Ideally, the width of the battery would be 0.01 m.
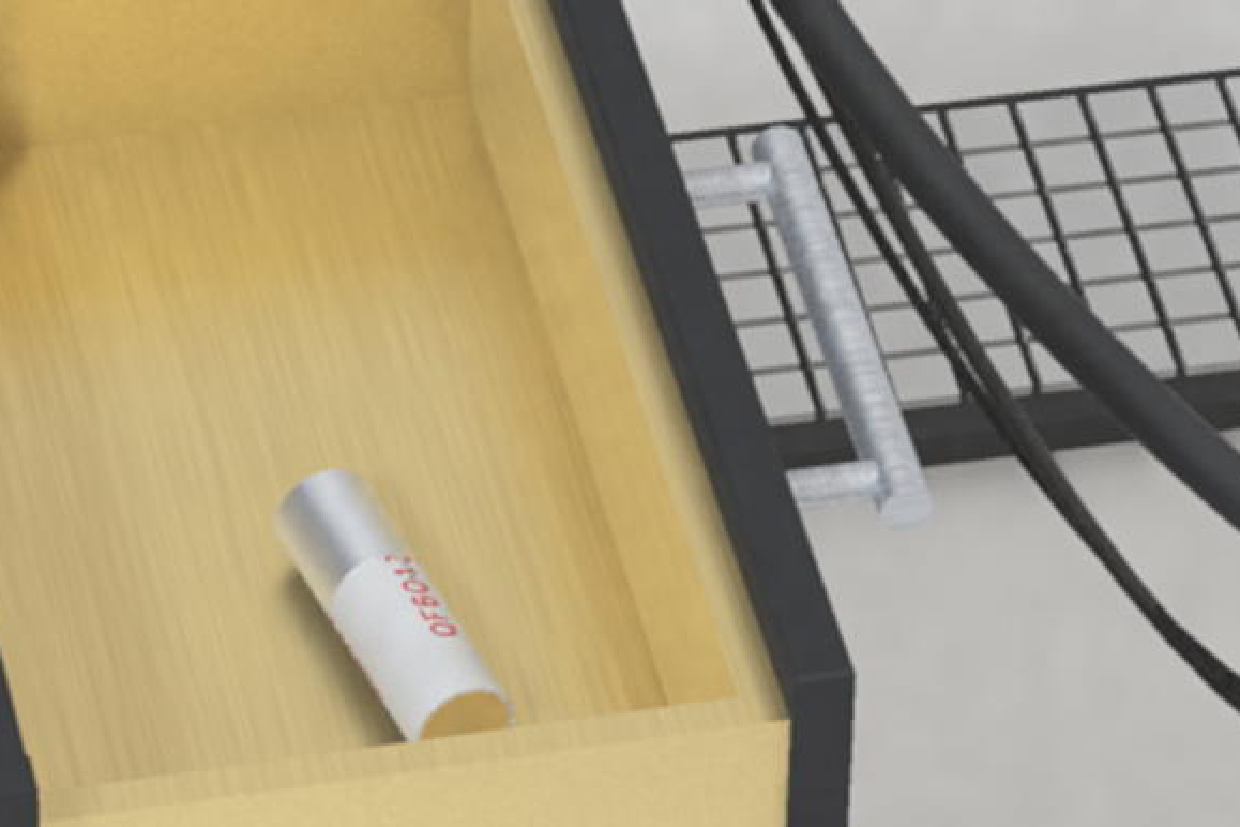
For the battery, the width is 0.02 m.
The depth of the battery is 1.85 m.
